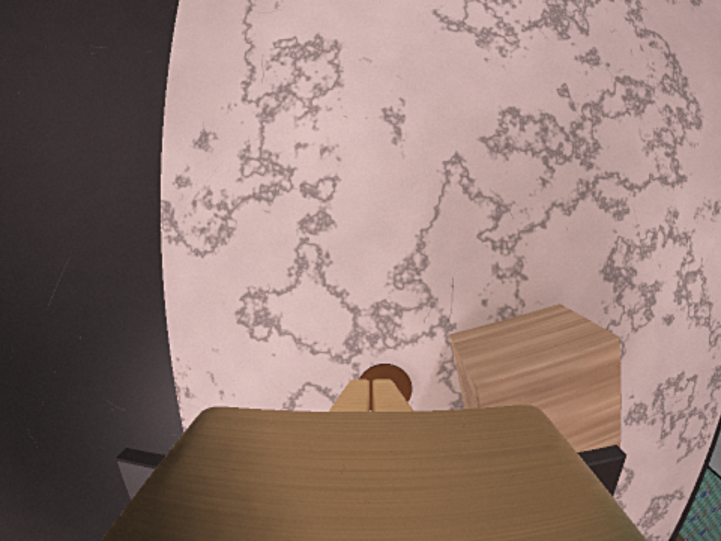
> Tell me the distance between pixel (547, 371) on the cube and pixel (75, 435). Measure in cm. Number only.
27.3
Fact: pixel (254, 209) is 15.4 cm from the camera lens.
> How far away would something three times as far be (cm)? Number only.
46.2
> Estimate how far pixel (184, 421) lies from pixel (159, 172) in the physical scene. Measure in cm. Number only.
11.8
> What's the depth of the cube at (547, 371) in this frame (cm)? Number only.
10.5
